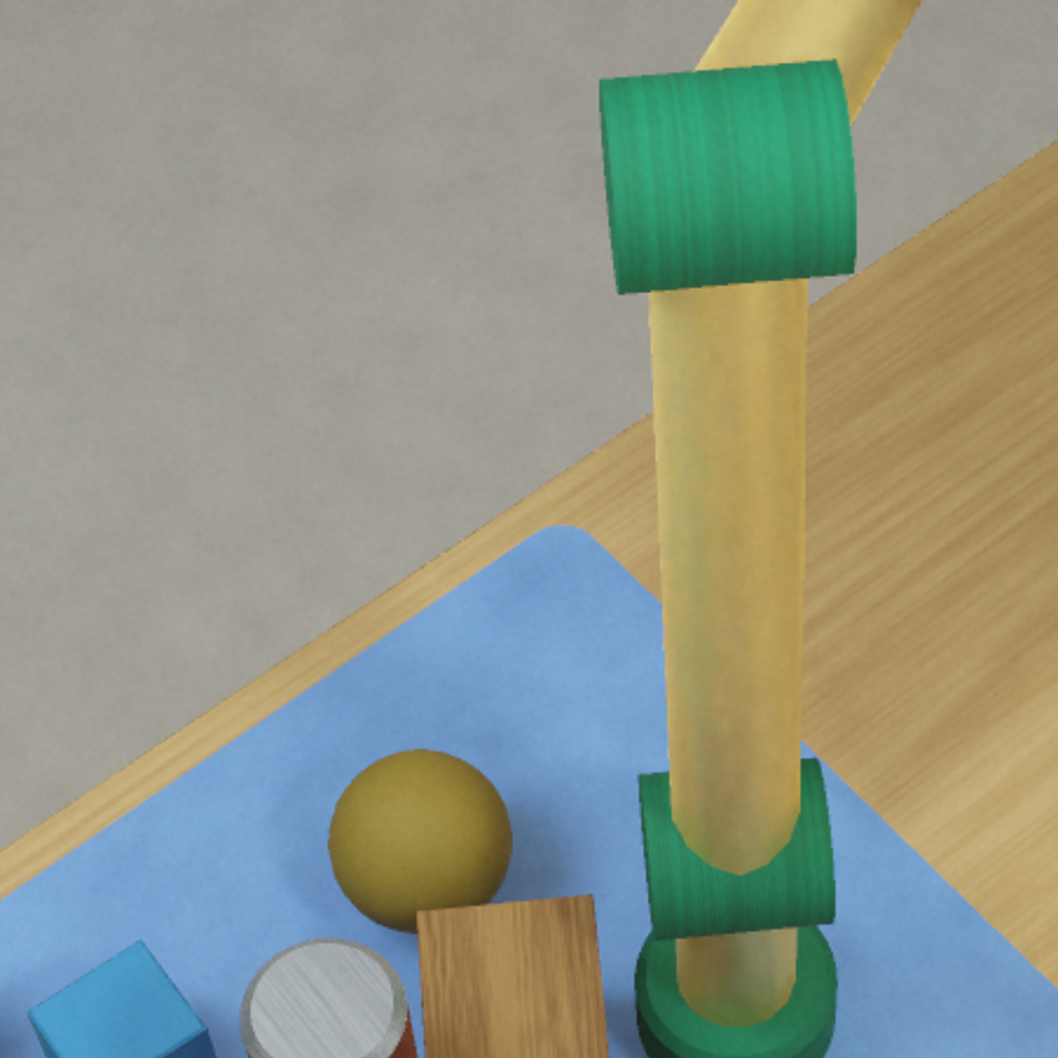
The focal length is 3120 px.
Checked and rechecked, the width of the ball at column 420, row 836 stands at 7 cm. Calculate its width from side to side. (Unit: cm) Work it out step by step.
Real size = 7.0 cm (your figure)
No estimate is needed, so the answer is 7.0 cm.
